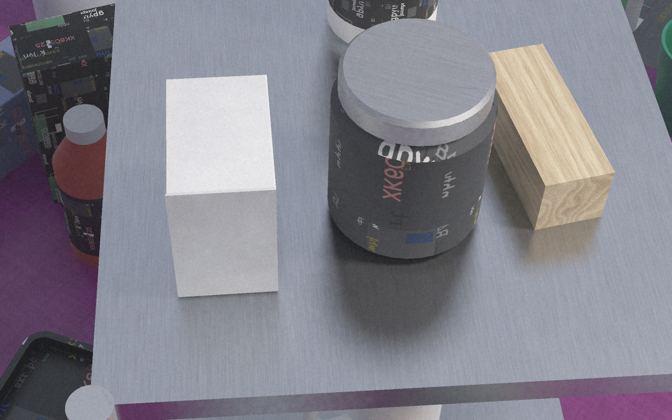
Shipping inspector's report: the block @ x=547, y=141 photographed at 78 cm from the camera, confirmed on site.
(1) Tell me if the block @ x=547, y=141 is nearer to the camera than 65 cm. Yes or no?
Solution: no
